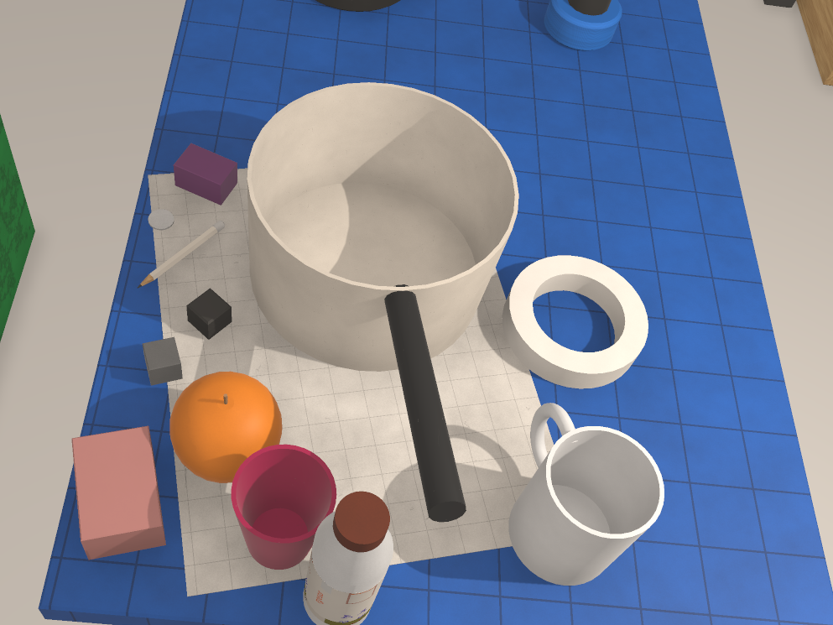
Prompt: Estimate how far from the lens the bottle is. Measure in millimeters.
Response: 506

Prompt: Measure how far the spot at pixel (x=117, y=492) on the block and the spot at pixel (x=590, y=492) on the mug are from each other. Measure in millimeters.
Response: 334

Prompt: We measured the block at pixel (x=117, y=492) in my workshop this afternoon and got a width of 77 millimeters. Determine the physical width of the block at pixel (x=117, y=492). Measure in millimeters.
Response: 77

